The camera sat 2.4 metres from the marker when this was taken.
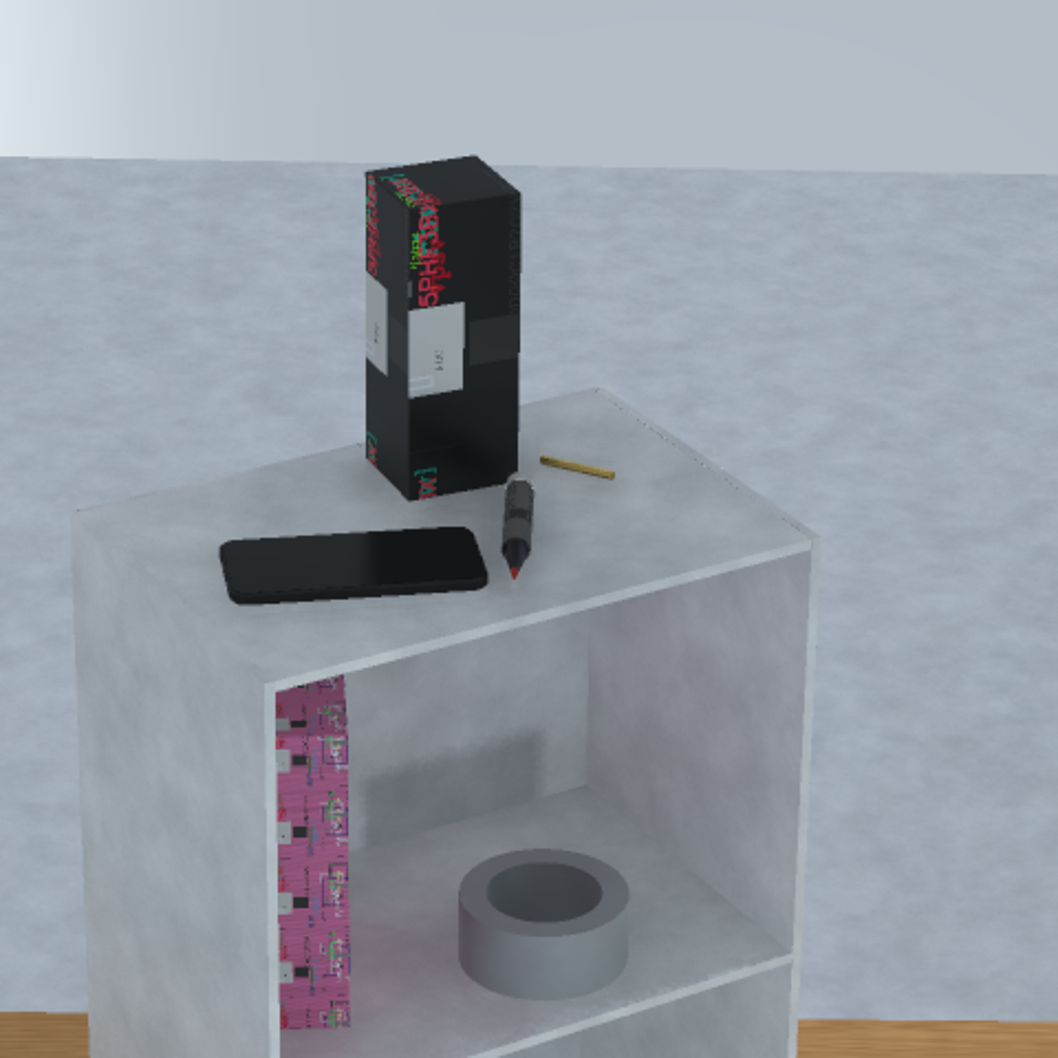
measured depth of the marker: 2.4 metres
